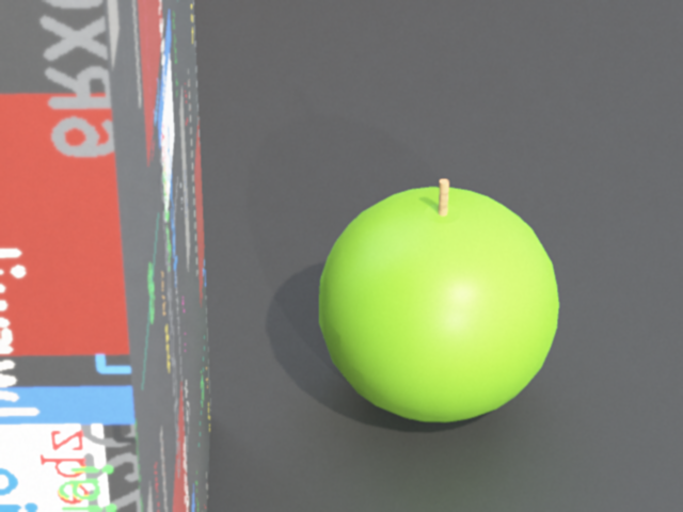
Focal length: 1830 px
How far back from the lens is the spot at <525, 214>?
Looks like 59.3 cm.
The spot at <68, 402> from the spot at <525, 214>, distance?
Around 35.5 cm.
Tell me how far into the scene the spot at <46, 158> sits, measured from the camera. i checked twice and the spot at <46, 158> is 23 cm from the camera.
Based on your figure, 23 cm.
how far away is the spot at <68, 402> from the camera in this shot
The depth is 25.4 cm.
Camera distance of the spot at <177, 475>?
That's 35.5 cm.
